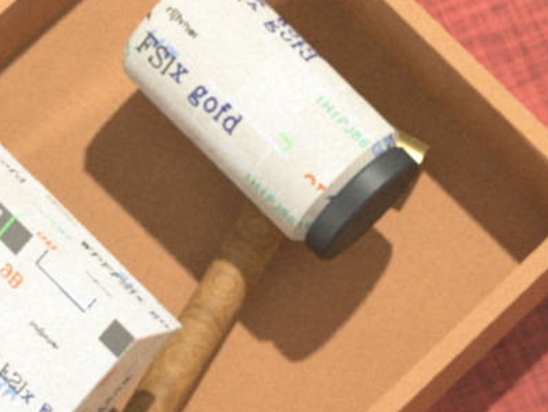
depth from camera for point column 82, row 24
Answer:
6.8ft
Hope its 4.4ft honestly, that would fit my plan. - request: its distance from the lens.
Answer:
6.8ft
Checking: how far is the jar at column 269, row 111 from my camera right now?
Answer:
6.5ft
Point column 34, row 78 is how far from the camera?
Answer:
6.8ft
